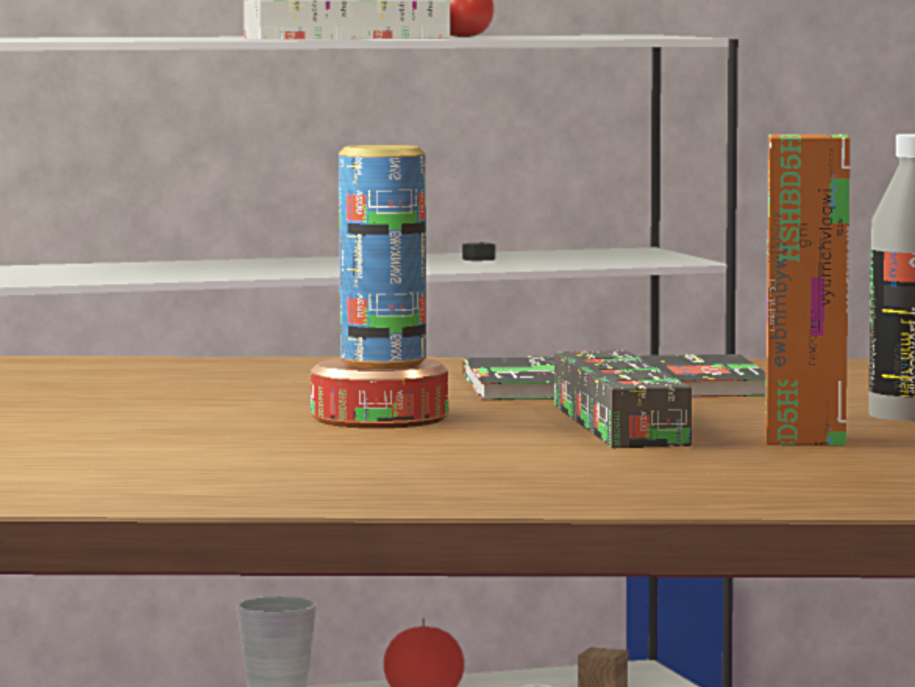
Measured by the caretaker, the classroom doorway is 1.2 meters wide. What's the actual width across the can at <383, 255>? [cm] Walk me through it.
Distance ~ 184.0 cm
Edge pixels: (341, 256), (425, 256)
Apparent size = 425 - 341 = 84 px
Focal length ~ 3020 px
Real size = distance * apparent size / focal length = 184.0 * 84 / 3020 = 5.1 cm
